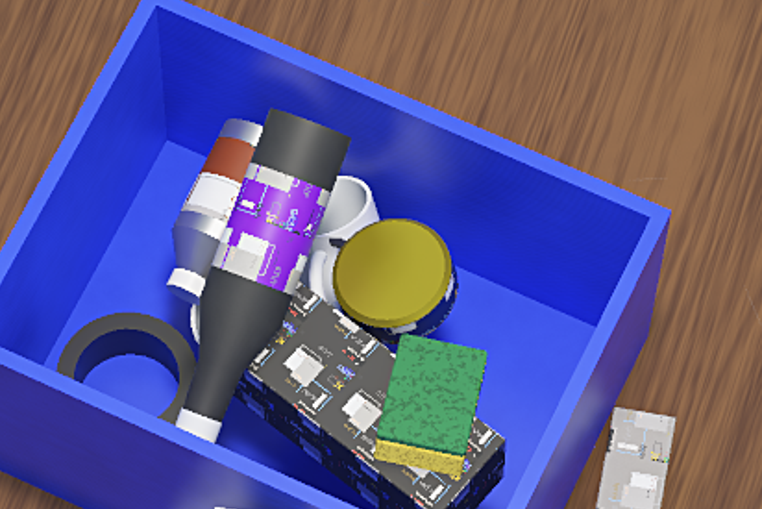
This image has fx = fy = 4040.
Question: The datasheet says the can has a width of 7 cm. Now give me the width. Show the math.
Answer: Physical span ≈ 7.0 cm (your figure)
Answer: 7.0 cm
